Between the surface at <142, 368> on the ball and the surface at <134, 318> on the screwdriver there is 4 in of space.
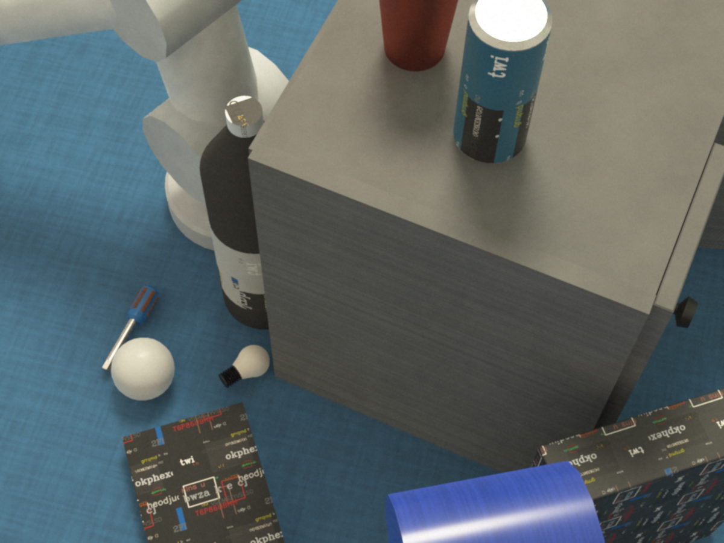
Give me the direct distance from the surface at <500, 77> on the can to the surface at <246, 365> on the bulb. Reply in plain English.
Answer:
The 3D distance between the surface at <500, 77> on the can and the surface at <246, 365> on the bulb comes to 23 in.
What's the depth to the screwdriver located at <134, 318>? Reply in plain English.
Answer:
The range from the camera to the screwdriver located at <134, 318> is 56 in.
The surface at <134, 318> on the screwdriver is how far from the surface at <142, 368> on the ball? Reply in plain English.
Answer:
Measured in 3D, the distance from the surface at <142, 368> on the ball to the surface at <134, 318> on the screwdriver is 4 in.
